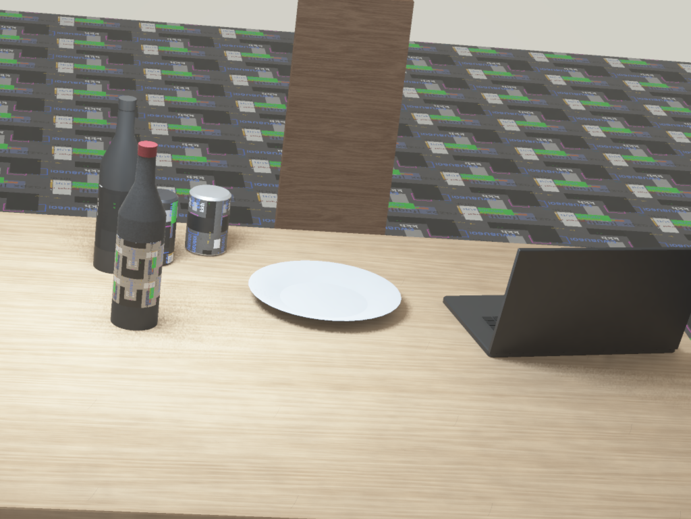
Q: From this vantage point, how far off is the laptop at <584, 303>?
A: 320 cm
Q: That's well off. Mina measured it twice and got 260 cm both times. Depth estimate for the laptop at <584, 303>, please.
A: 260 cm
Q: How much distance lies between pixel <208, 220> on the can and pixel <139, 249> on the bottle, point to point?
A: 30 cm
